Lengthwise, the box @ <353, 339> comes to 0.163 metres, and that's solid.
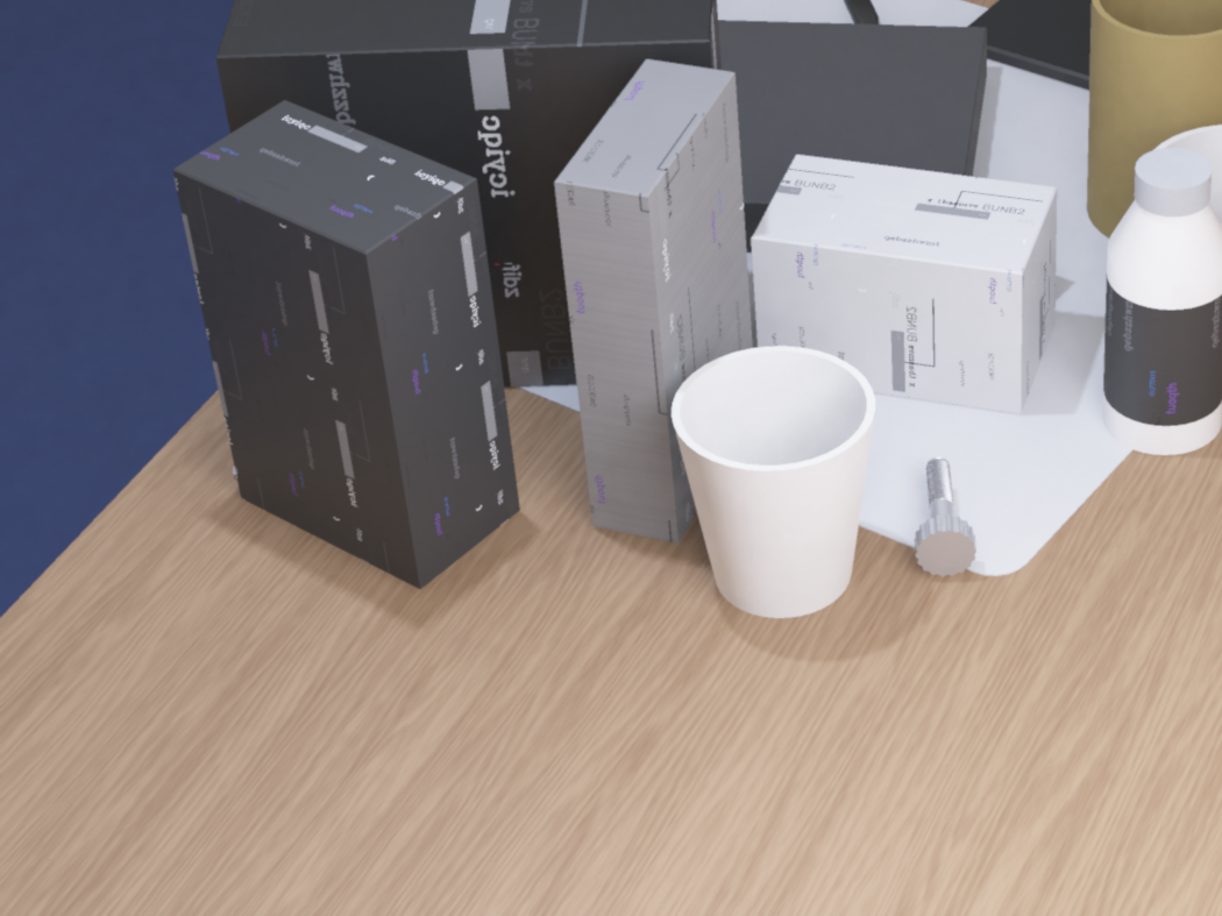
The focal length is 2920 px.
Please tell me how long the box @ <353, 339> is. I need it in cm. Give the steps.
Real size ≈ 16.3 cm (from the question)
So the length is 16.3 cm.
